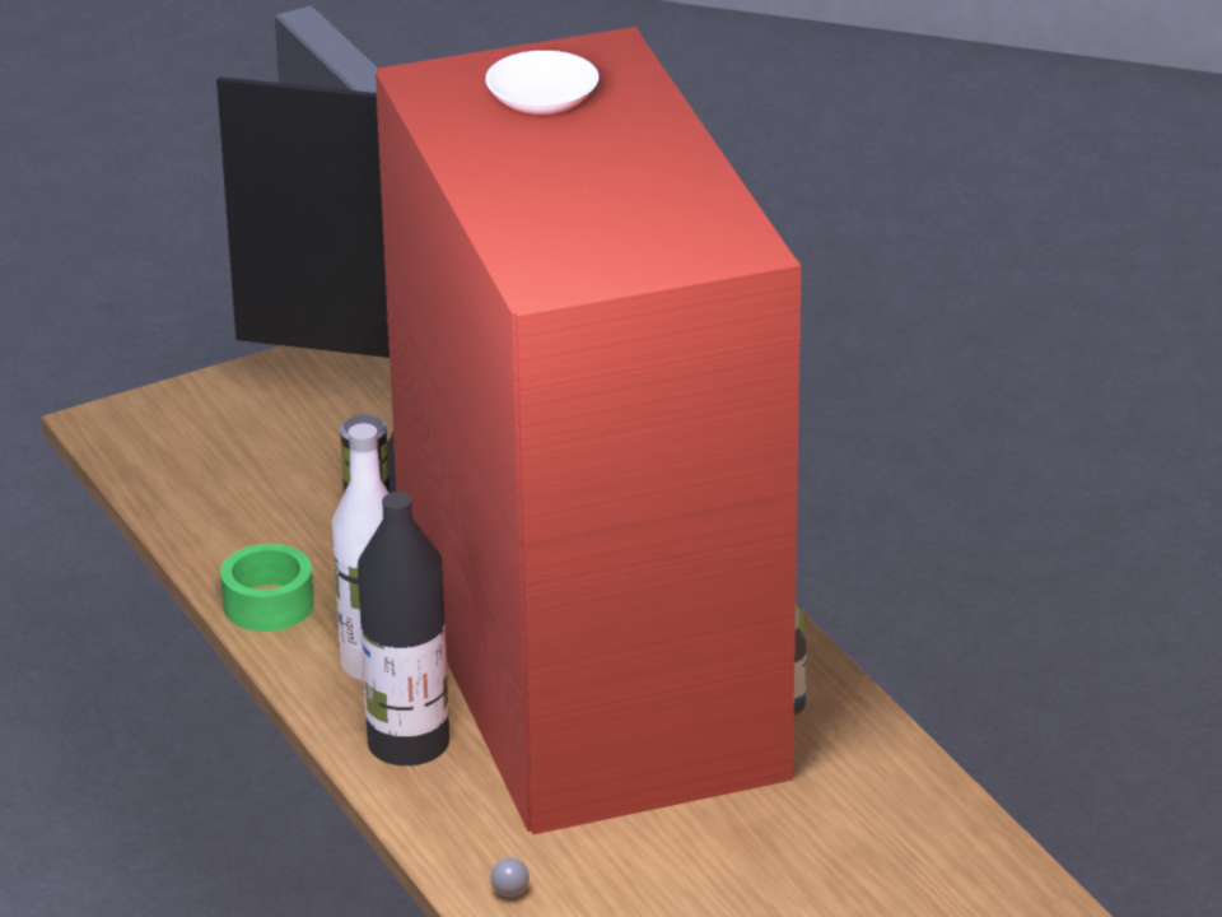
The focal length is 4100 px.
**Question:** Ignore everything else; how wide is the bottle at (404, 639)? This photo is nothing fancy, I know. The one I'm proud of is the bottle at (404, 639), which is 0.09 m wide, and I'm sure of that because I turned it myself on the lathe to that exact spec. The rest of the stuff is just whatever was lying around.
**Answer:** 0.09 m wide.

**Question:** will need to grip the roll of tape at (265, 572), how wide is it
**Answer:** 0.1 m

